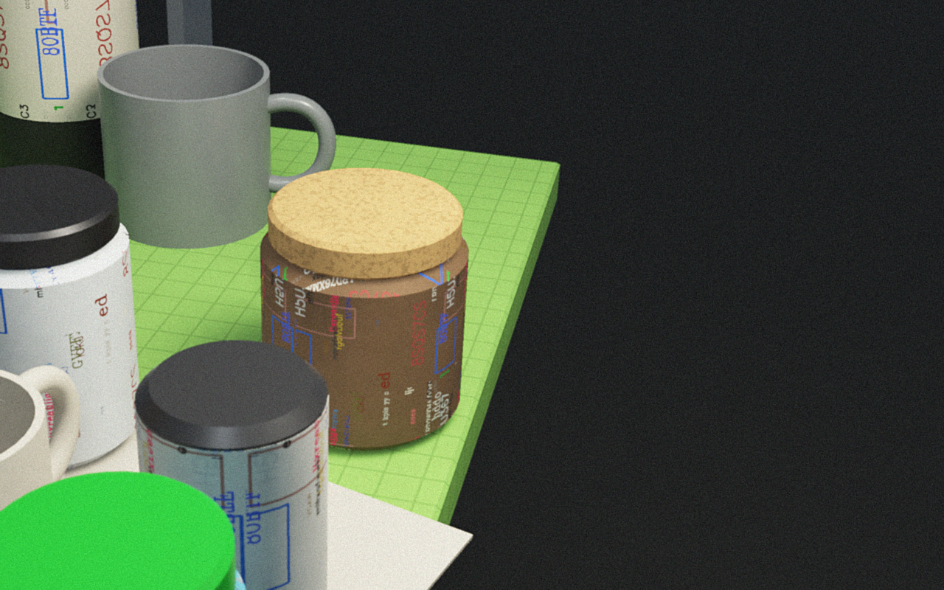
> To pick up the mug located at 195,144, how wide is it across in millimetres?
~124 millimetres
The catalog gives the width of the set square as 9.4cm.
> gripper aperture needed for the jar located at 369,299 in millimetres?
~85 millimetres
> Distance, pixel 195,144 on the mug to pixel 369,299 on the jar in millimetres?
~215 millimetres
